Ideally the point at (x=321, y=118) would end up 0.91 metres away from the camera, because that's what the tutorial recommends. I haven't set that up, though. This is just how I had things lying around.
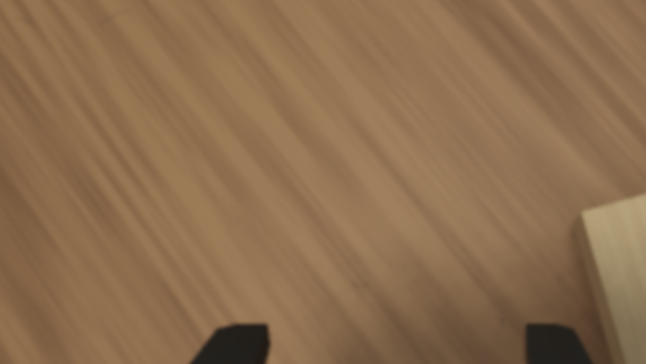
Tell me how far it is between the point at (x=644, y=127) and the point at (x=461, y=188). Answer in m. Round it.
0.06 metres.
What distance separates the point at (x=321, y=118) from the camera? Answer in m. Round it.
0.25 metres.
